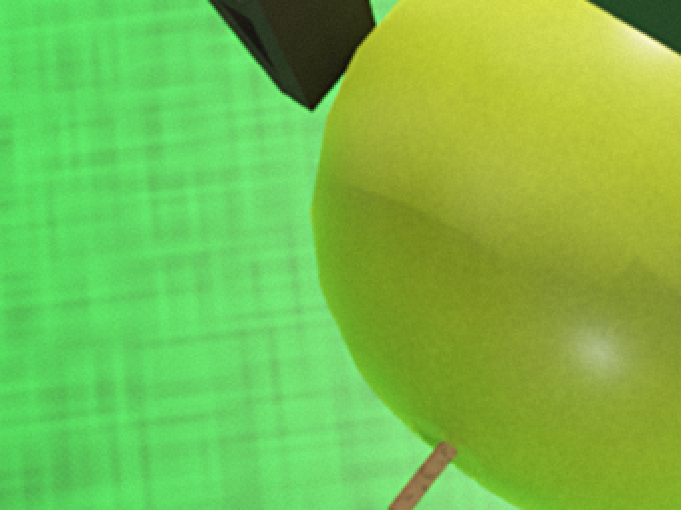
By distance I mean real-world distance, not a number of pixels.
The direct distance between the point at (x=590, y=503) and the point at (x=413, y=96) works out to 5.1 cm.
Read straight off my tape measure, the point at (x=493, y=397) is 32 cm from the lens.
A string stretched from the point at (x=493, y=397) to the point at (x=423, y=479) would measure 1.9 cm.
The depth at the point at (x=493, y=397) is 32 cm.
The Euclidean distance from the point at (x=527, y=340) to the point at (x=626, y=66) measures 3.2 cm.
